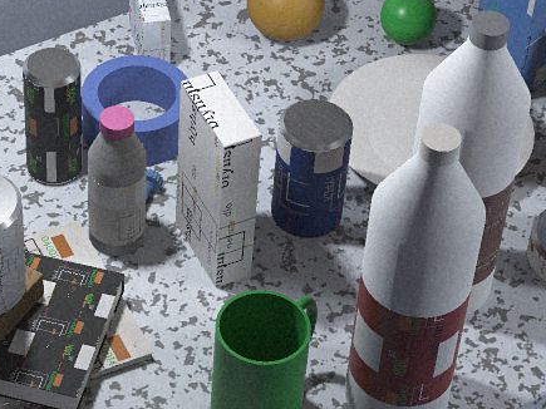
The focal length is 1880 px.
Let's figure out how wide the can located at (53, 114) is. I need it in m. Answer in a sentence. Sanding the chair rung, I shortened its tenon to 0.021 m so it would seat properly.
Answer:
Width-wise, the can located at (53, 114) comes in at 0.05 m.
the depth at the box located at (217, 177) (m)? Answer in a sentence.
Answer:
Measured from the camera, the box located at (217, 177) is 1.6 m away.
